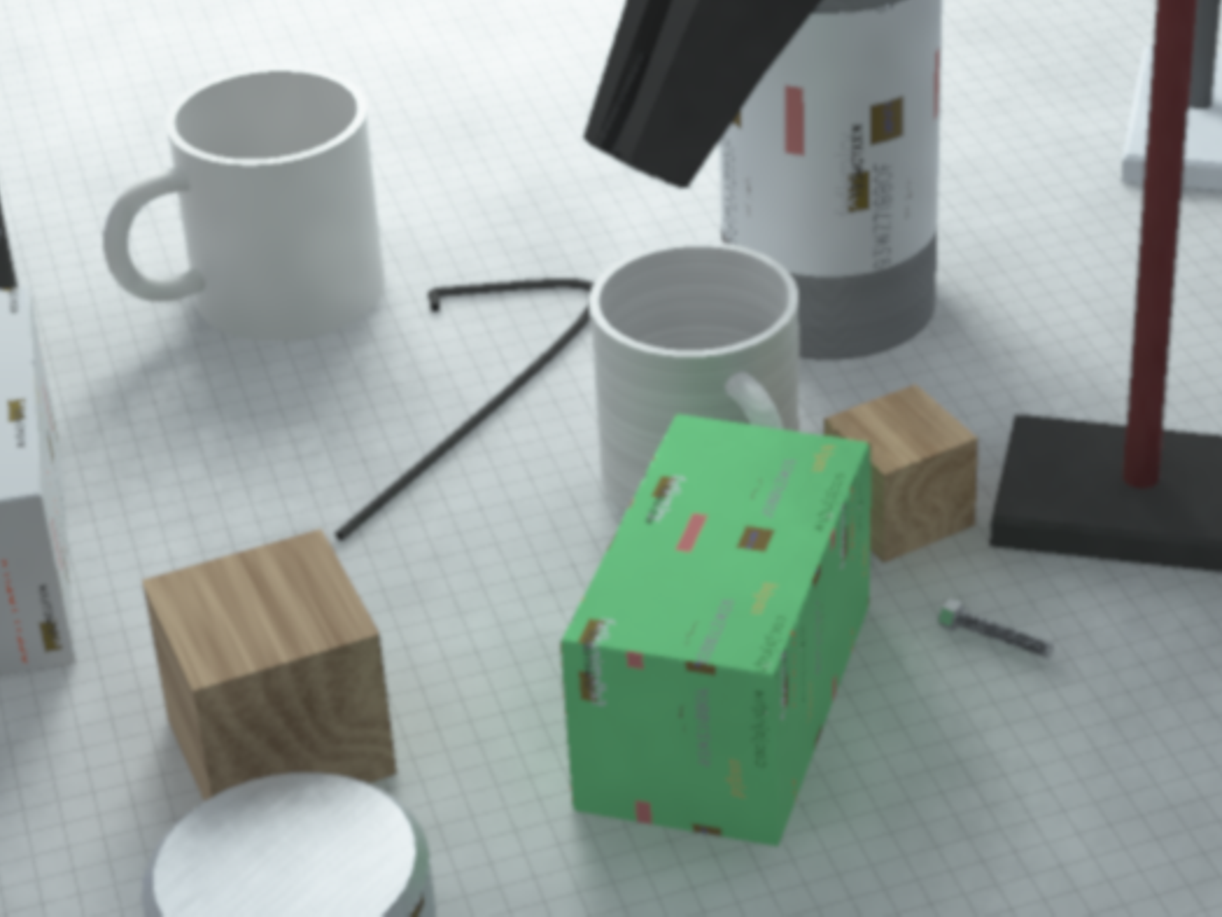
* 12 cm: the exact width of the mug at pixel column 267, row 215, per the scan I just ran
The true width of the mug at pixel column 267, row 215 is 12 cm.
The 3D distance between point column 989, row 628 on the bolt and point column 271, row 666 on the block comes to 29 cm.
